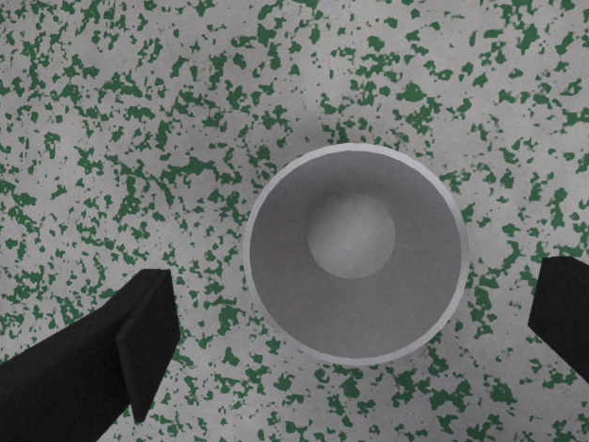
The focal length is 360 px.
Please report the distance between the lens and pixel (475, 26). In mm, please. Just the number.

227

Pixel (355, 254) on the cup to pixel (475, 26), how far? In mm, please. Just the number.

160

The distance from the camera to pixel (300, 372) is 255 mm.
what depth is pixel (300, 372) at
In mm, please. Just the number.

255

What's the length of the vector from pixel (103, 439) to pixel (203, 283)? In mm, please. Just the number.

153

